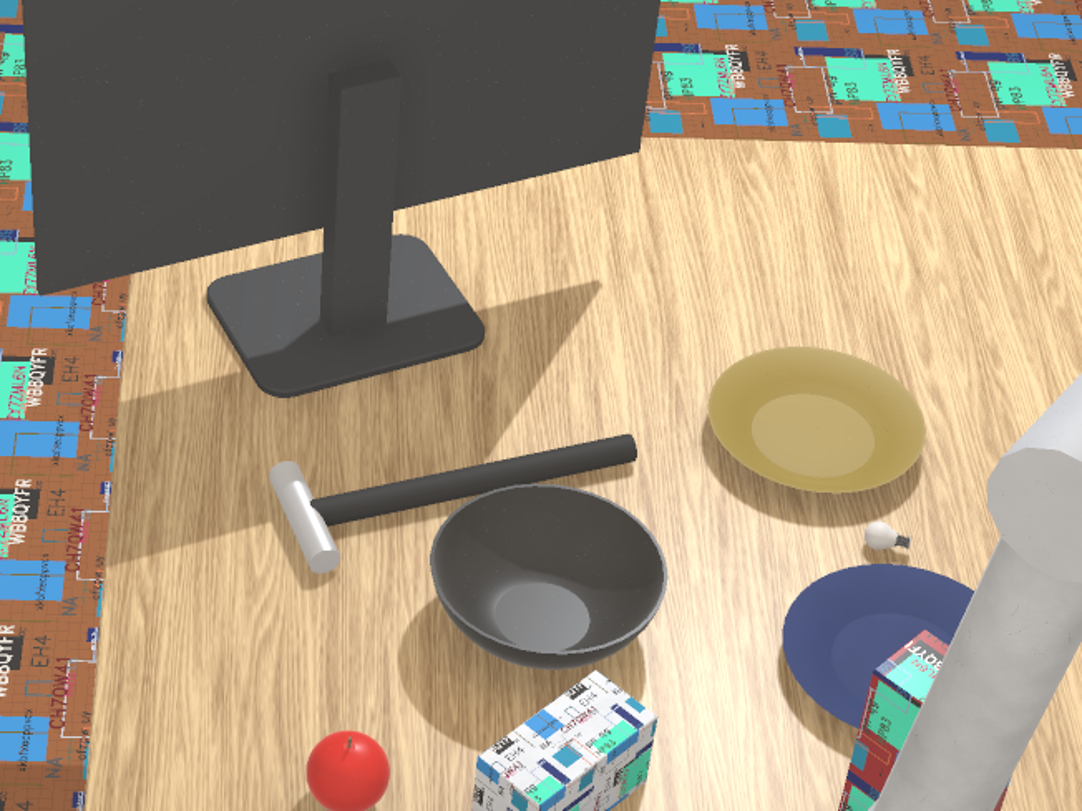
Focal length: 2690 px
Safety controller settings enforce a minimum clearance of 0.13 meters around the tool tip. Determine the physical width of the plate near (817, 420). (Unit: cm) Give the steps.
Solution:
Distance from the camera ≈ 234.0 cm
Endpoints: (709, 419), (923, 419)
Span in pixels = 923 - 709 = 214 px
Physical span = distance from the camera * span in pixels / focal length = 234.0 * 214 / 2690 = 18.6 cm
